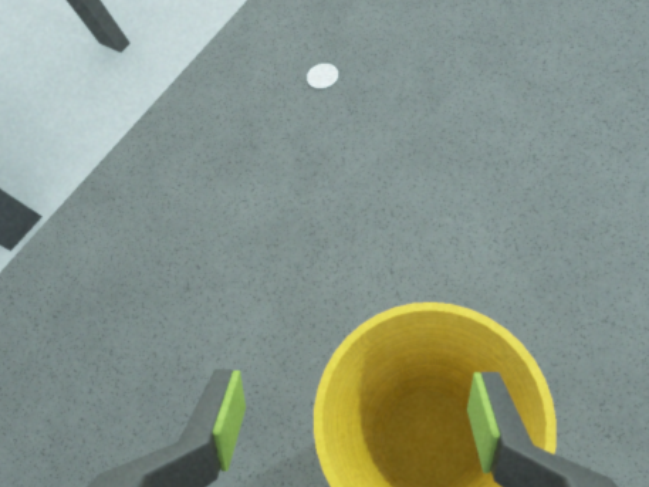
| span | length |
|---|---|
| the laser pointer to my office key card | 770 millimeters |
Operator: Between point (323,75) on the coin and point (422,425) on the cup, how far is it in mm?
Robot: 275 millimeters
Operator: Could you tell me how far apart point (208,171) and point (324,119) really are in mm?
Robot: 96 millimeters
